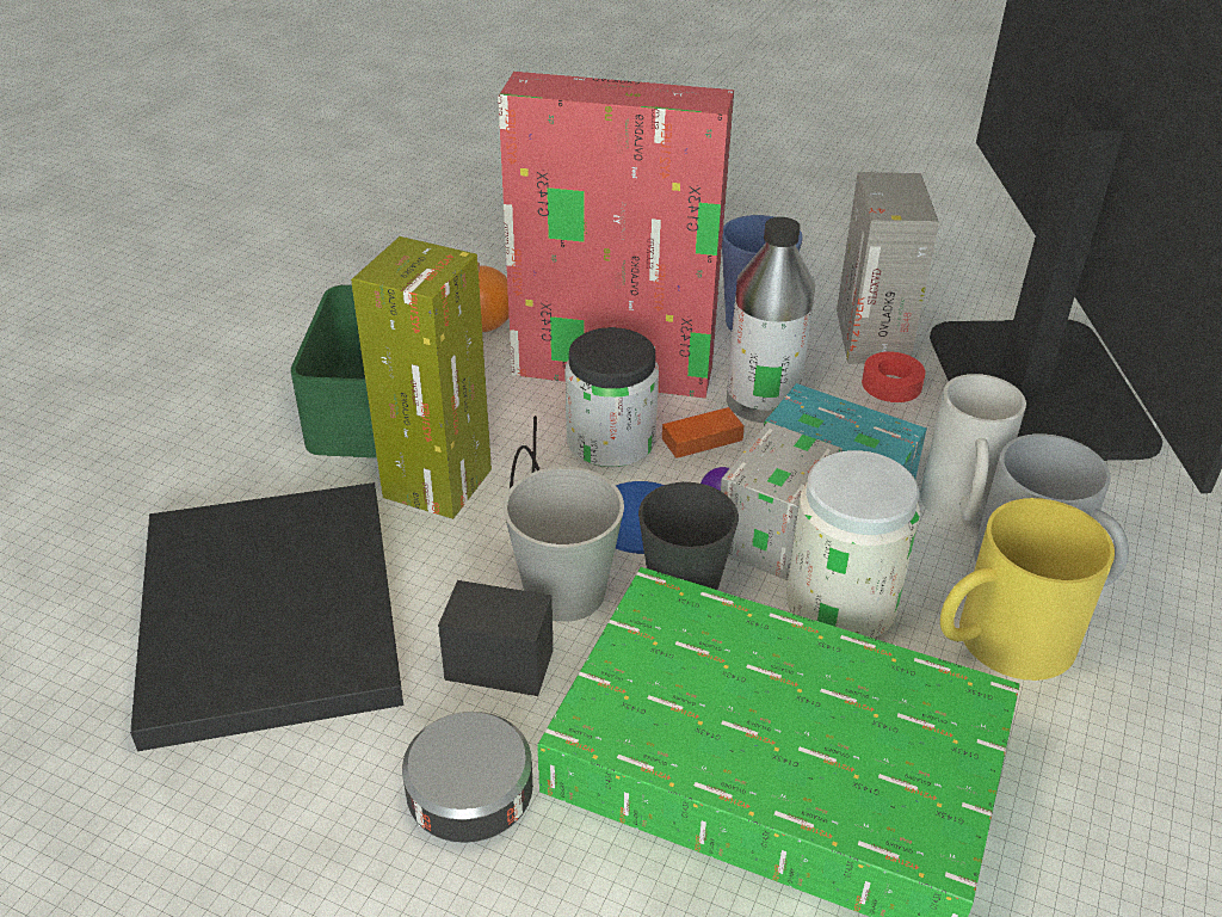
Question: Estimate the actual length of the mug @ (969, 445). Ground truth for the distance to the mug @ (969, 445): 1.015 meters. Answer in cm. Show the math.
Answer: Depth ≈ 101.5 cm (from the question)
Opposite edges: (953, 523), (990, 376)
Size in pixels = sqrt((990 - 953)^2 + (523 - 376)^2) = 152 px
Focal length ≈ 1210 px
Real size = depth * size in pixels / focal length = 101.5 * 152 / 1210 = 12.8 cm
